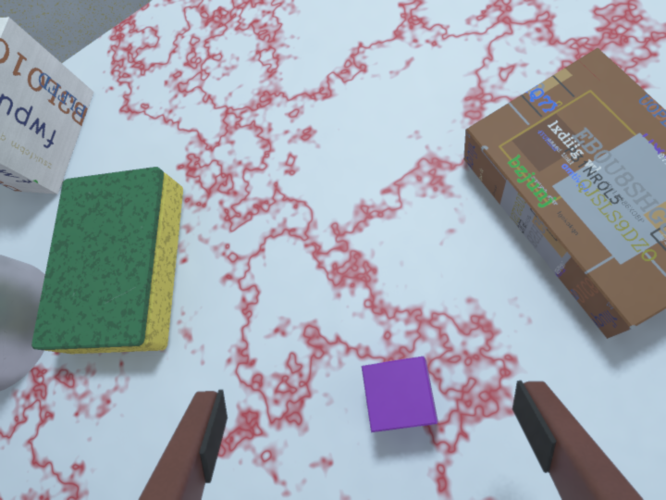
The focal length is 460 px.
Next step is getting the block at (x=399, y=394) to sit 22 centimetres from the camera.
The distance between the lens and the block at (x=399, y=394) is 19.6 centimetres.
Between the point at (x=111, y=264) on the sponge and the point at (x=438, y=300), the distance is 17.4 centimetres.
